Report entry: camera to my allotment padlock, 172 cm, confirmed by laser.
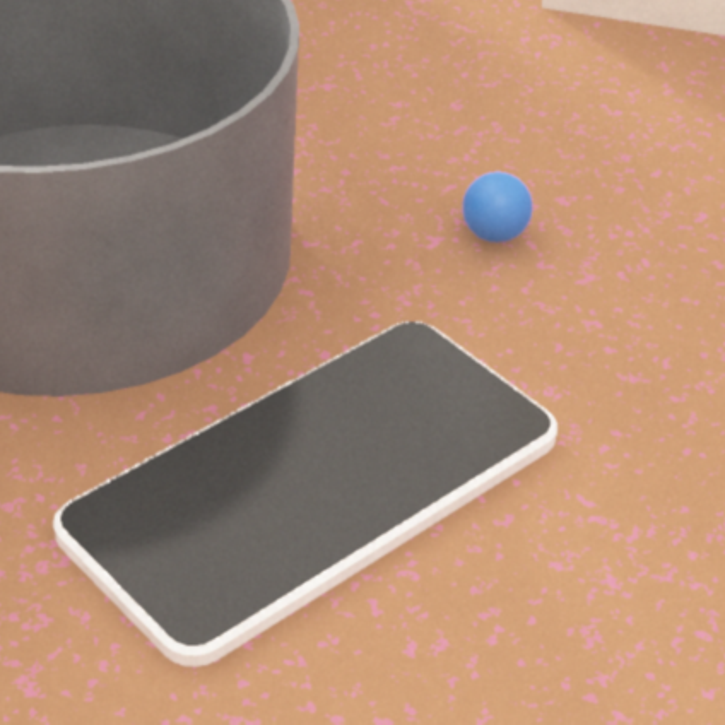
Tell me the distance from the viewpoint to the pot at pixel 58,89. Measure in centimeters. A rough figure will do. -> 71 cm
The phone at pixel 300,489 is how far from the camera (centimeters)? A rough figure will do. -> 56 cm
